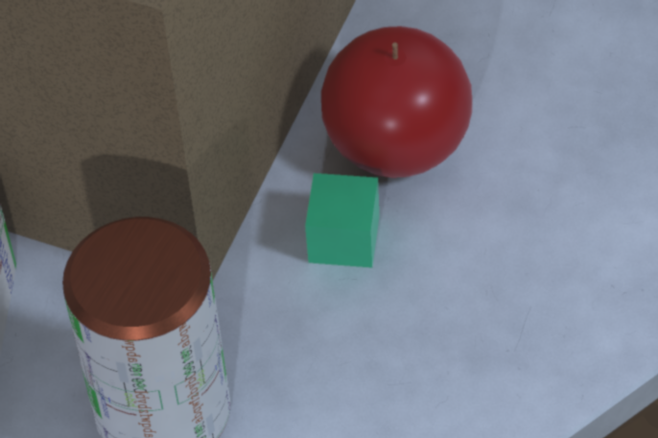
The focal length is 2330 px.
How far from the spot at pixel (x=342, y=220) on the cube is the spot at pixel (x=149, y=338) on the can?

It's about 16.8 cm.

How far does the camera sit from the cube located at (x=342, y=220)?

Maybe 115.5 cm.

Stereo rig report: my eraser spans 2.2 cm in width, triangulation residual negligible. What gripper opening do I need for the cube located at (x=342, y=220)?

Somewhere near 3.7 cm.

